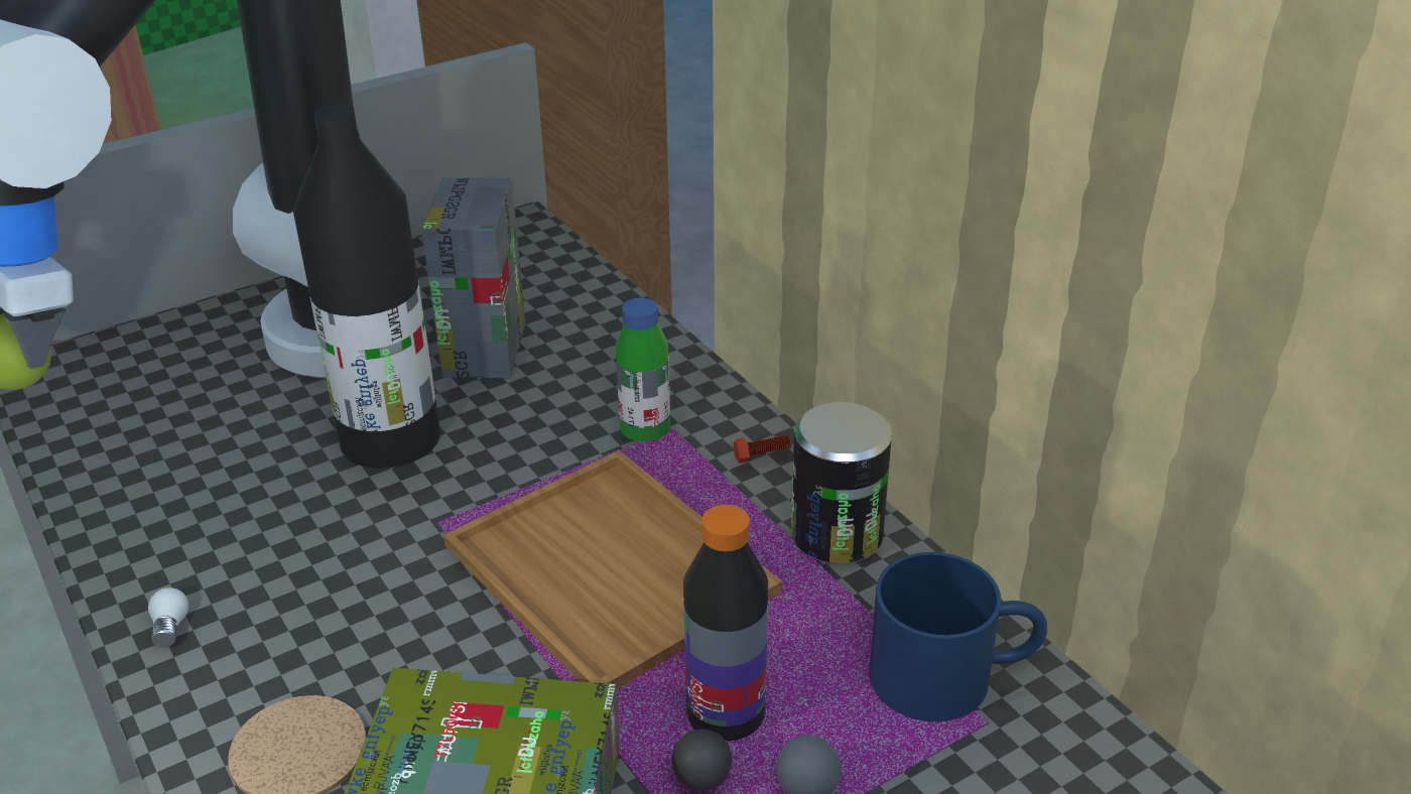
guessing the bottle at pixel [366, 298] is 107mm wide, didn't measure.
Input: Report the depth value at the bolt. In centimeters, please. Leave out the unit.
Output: 123.9
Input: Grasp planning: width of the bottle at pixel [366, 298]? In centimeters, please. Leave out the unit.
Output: 8.6
